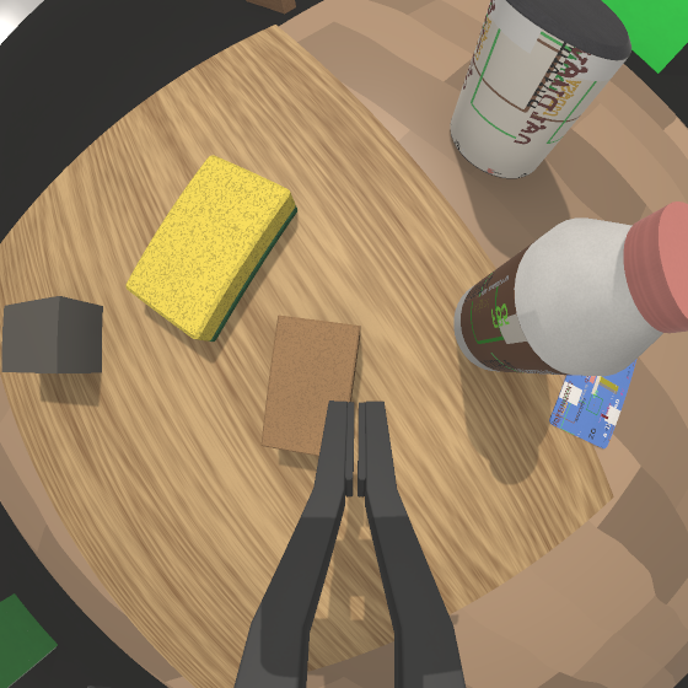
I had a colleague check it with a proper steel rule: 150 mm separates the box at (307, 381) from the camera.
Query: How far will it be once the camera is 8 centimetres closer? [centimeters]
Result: 7 centimetres
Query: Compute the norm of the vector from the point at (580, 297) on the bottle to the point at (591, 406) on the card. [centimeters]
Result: 14 centimetres
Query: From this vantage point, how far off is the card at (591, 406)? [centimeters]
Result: 17.3 centimetres
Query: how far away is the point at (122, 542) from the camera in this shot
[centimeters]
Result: 18.4 centimetres
